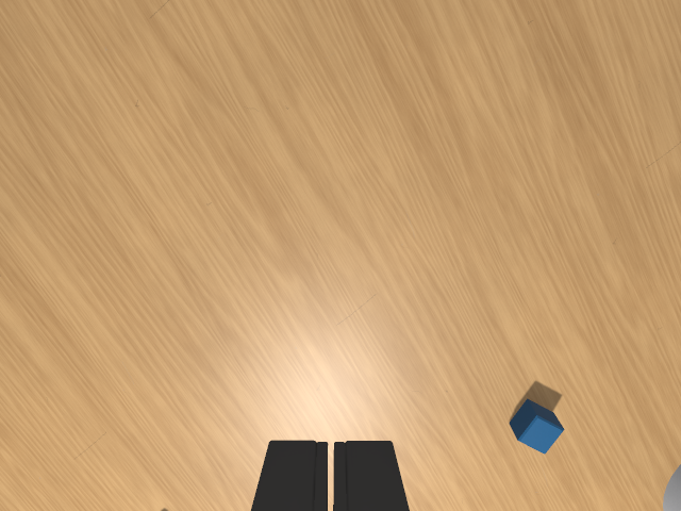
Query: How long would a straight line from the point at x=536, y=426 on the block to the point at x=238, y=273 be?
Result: About 0.19 m, straight-line.
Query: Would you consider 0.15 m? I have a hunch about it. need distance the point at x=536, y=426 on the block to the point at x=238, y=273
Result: About 0.19 m, straight-line.
